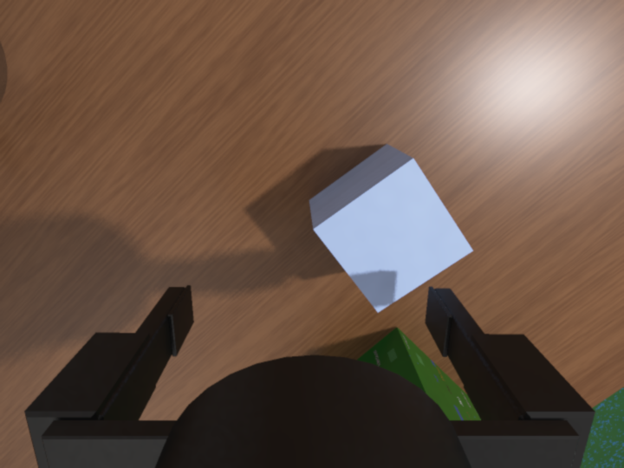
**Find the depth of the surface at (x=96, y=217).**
The camera is 24.2 centimetres from the surface at (x=96, y=217).

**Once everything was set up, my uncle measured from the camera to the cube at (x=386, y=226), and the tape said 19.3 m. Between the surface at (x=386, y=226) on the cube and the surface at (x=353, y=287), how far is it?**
Looks like 8 centimetres.

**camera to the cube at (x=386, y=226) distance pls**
That 19.3 m doesn't fit this picture. I'd estimate 19.3 centimetres.

